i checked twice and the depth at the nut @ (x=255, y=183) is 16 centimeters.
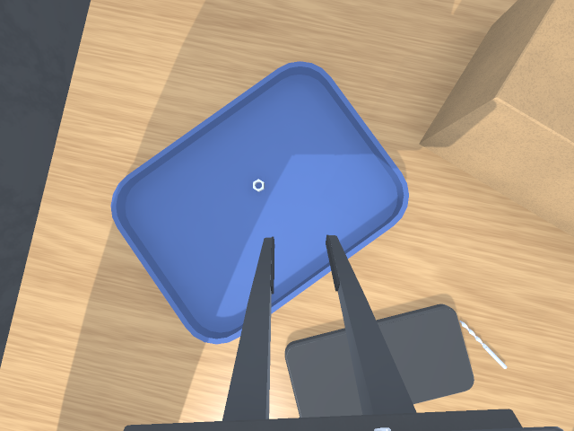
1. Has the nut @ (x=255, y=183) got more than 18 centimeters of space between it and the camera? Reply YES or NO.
NO
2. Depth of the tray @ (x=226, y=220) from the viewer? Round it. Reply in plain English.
That's 16 centimeters.
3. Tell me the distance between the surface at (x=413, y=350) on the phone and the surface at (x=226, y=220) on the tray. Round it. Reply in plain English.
16 centimeters
